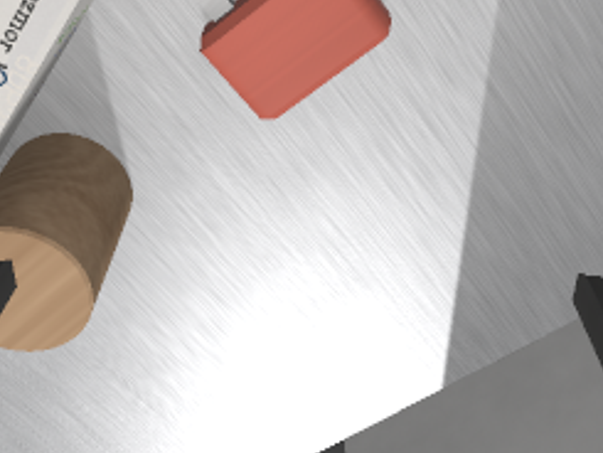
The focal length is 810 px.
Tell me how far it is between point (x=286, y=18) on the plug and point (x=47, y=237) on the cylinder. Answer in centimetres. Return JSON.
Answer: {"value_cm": 7.7}
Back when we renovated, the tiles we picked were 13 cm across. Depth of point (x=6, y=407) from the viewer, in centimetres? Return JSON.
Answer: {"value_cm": 28.8}
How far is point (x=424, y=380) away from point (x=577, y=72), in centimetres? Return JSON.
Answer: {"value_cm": 11.7}
